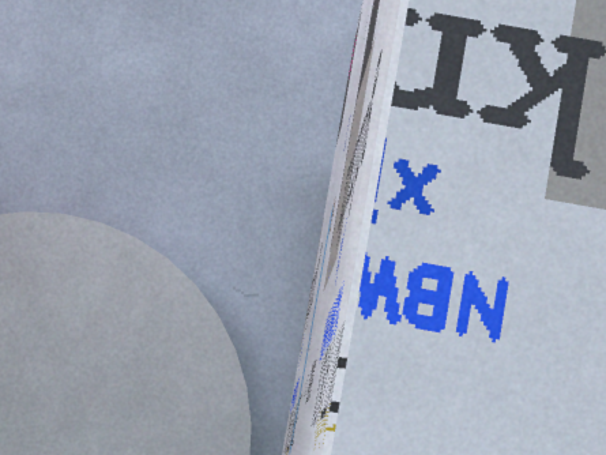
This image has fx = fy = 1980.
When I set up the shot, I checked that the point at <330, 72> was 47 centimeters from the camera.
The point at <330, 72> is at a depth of 47 centimeters.
